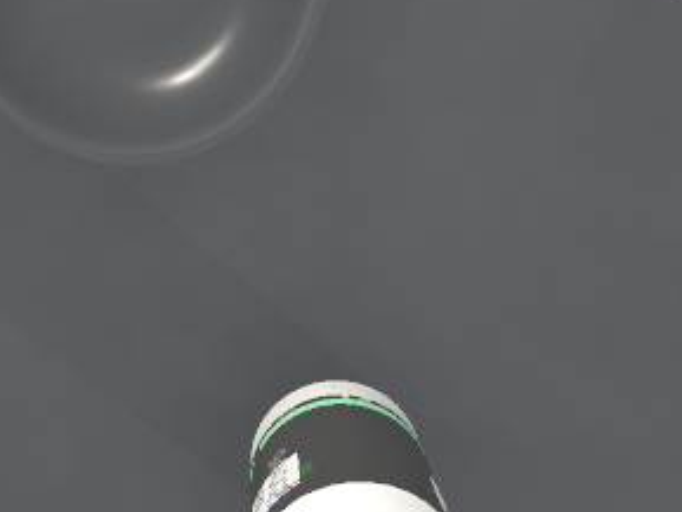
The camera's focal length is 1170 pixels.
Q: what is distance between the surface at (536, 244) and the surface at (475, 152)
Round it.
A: 3 cm
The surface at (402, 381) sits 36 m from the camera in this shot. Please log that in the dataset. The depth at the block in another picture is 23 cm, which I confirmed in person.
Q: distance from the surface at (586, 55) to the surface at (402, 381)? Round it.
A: 11 cm
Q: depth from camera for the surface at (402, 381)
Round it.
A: Roughly 36 cm. The 36 m figure must have the wrong number or unit.
